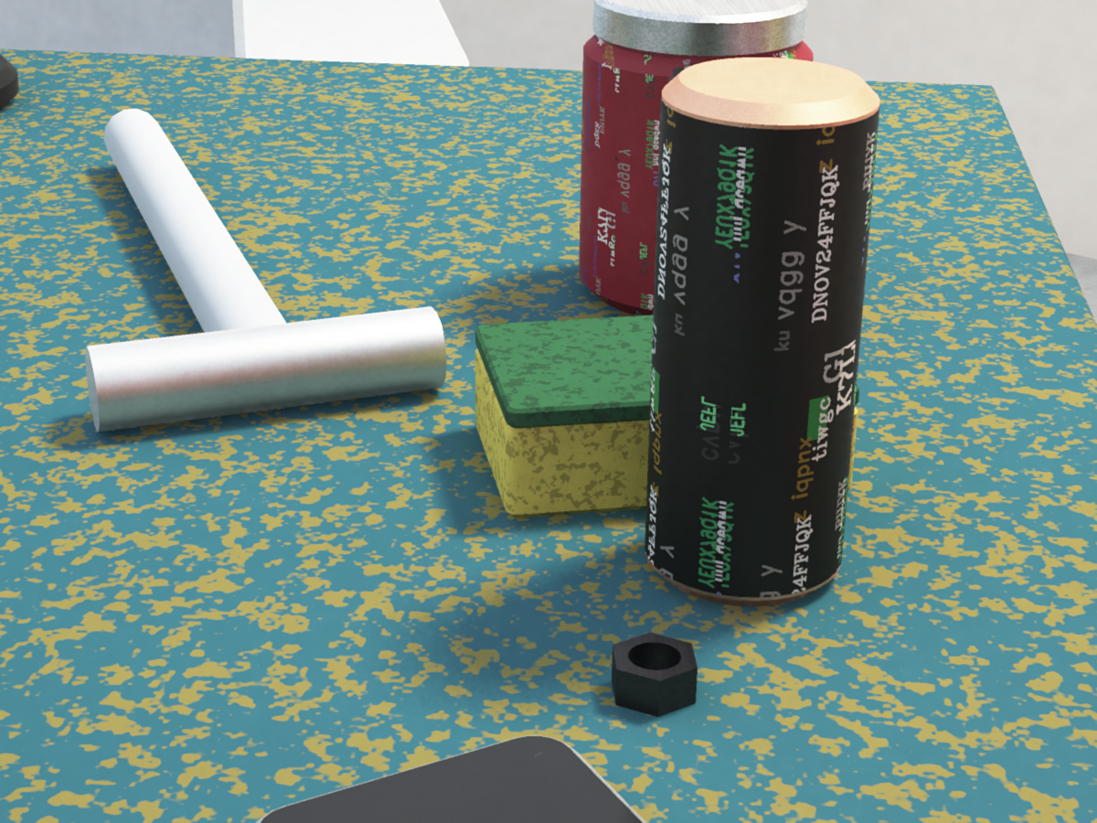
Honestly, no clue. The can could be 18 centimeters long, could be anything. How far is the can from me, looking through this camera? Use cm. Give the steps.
Physical size ≈ 13.9 cm
Edge pixels: (749, 605), (772, 58)
Apparent size = √((772 - 749)² + (605 - 58)²) = 547 px
Focal length ≈ 1930 px
Depth = focal length · physical size / apparent size = 1930 · 13.9 / 547 = 49.0 cm
